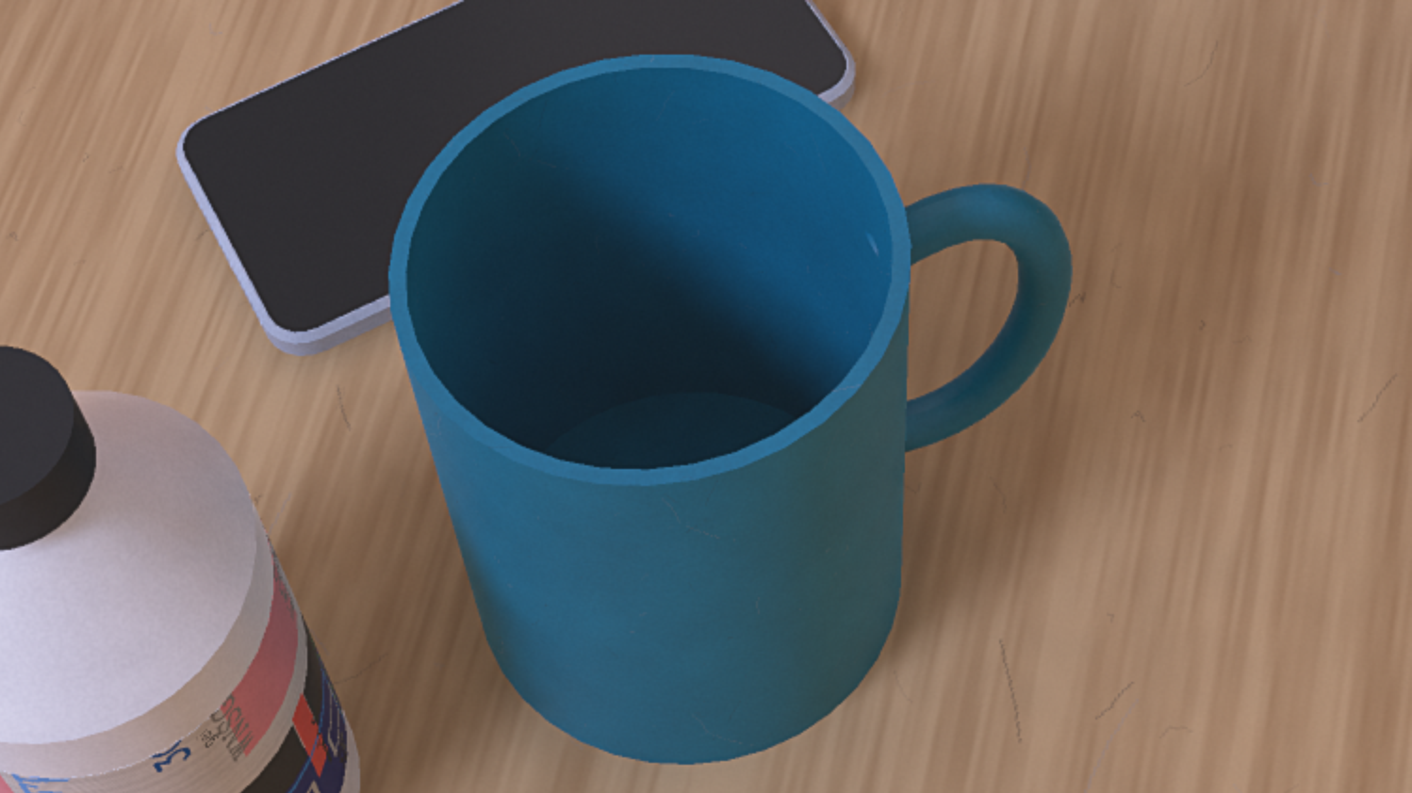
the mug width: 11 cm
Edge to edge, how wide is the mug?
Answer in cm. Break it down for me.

True span = 11.0 cm (given)
There's nothing to calculate: the width is 11.0 cm.
